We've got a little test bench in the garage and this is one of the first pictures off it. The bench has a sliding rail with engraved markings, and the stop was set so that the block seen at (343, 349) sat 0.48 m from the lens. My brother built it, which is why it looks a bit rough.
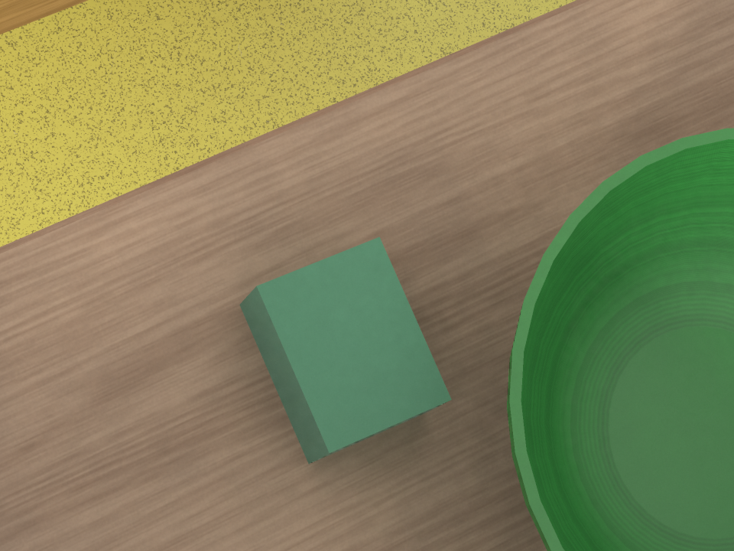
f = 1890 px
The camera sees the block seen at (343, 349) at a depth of 0.48 m.
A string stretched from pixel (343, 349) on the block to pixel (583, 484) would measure 0.079 m.
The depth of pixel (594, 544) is 0.496 m.
